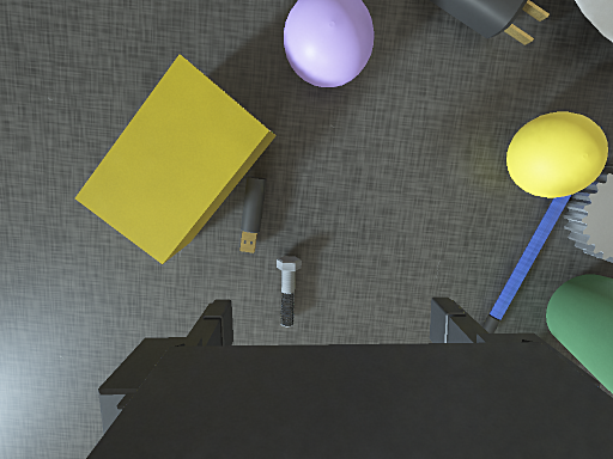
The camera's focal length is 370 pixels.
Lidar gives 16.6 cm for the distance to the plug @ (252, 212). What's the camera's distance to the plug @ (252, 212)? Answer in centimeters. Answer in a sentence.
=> The distance from the camera to the plug @ (252, 212) is 16.6 cm.
